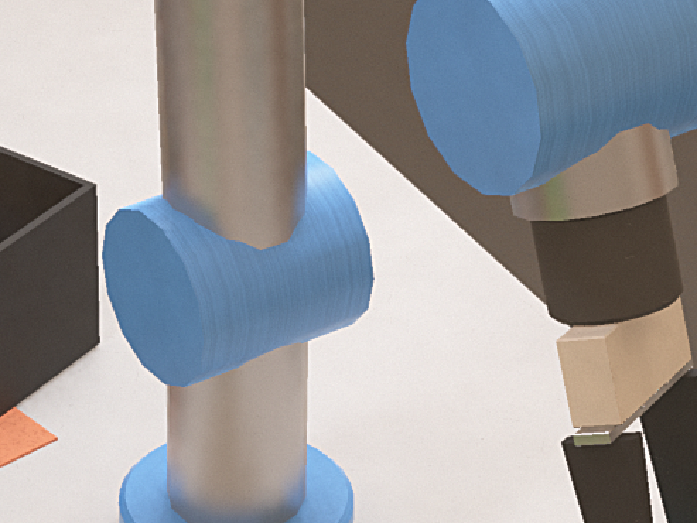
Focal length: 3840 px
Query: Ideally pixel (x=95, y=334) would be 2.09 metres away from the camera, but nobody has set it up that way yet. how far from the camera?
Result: Approx. 2.44 metres
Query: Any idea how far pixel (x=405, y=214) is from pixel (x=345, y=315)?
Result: Approx. 0.42 metres
